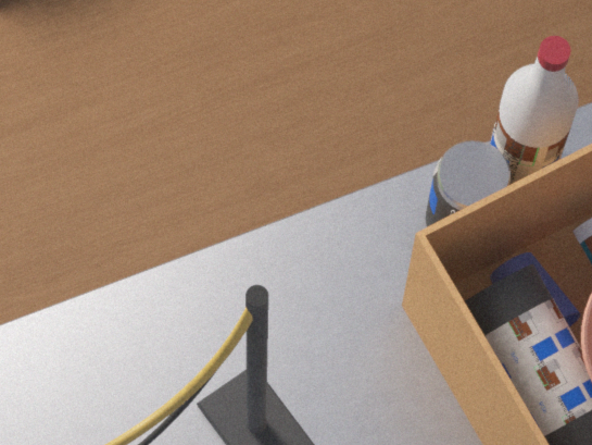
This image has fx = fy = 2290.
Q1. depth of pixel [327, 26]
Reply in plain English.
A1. Maybe 323cm.

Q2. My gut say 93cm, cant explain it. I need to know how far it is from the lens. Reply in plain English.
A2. I'd say 323cm.

